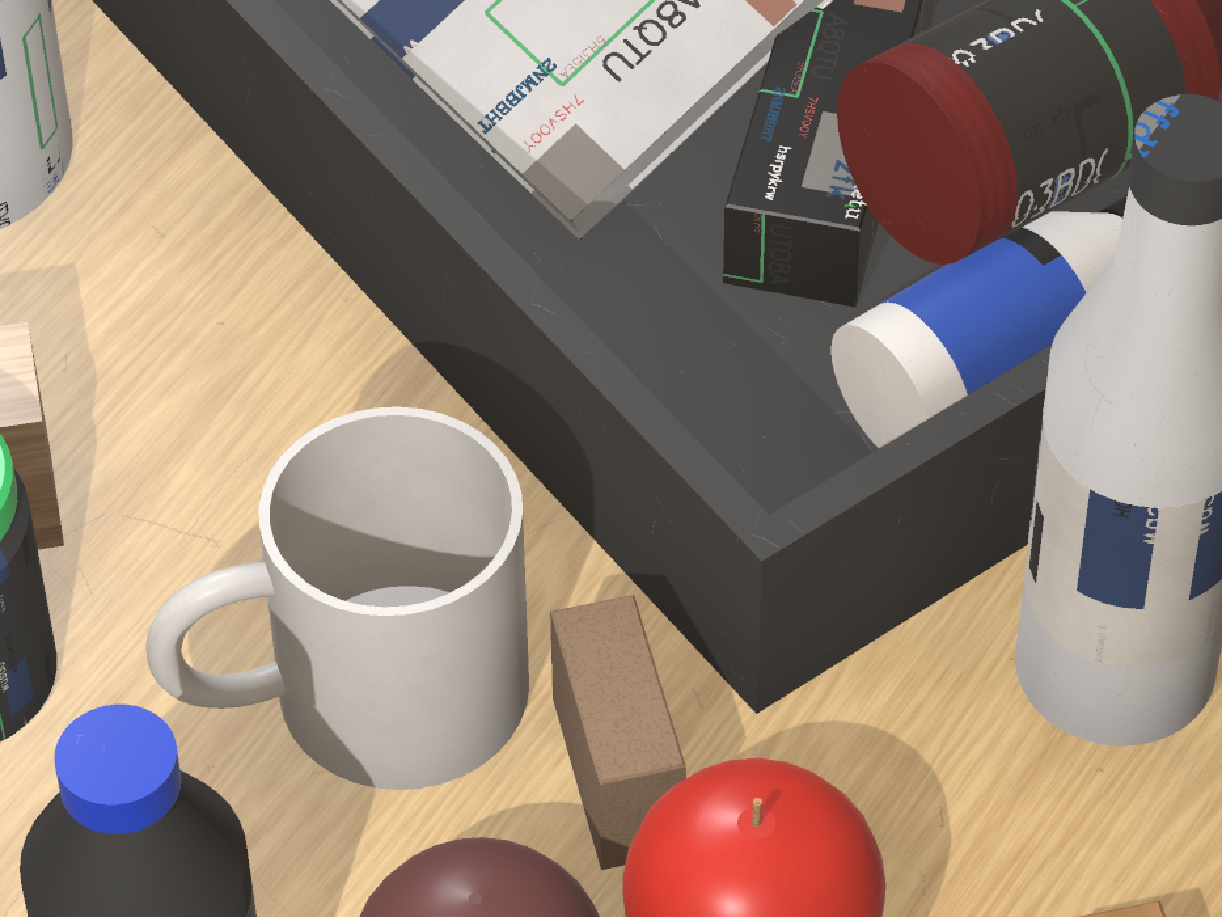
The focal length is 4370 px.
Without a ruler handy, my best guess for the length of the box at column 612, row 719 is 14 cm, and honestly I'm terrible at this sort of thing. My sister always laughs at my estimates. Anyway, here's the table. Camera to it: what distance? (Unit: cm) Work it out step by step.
Physical size ~ 6.5 cm
Edge pixels: (583, 606), (643, 819)
Size in the image = sqrt((643 - 583)**2 + (819 - 606)**2) = 221 px
Depth = focal length * physical size / size in the image = 4370 * 6.5 / 221 = 128.5 cm
